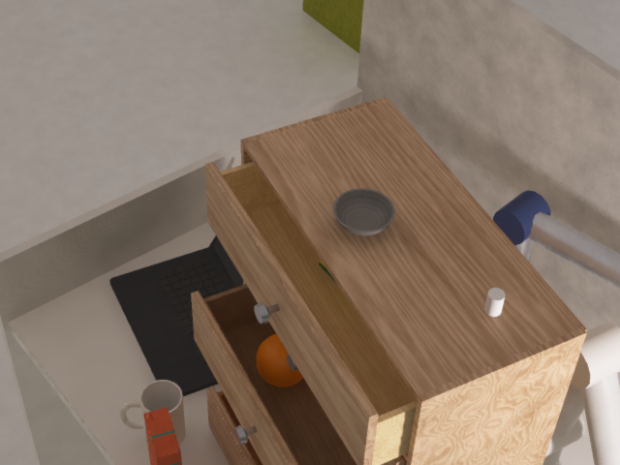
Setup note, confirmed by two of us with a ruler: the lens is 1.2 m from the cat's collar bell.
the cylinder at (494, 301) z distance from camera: 1.29 m.
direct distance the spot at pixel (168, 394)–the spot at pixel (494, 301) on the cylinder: 0.79 m.
